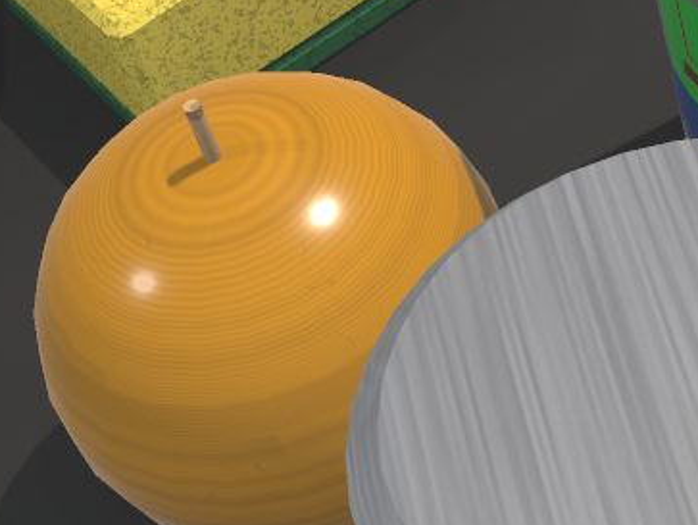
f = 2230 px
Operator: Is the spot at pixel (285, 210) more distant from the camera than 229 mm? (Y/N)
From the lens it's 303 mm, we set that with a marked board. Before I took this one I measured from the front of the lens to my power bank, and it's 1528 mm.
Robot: Y.
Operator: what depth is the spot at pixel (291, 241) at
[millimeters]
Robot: 301
